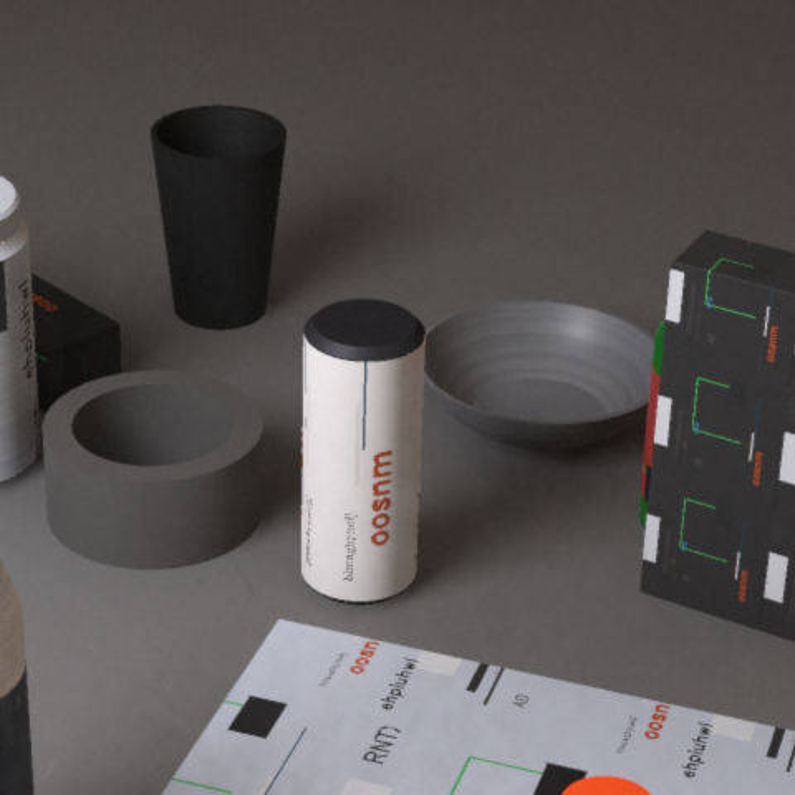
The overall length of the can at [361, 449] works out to 139 mm.
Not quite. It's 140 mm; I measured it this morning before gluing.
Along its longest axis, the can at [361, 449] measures 140 mm.
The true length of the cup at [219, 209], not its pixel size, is 122 mm.
